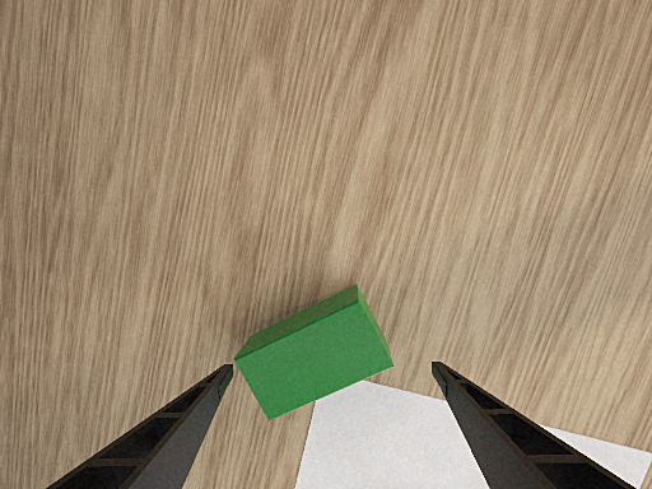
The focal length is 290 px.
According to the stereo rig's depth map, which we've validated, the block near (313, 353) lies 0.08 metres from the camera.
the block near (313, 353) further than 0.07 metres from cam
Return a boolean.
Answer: True
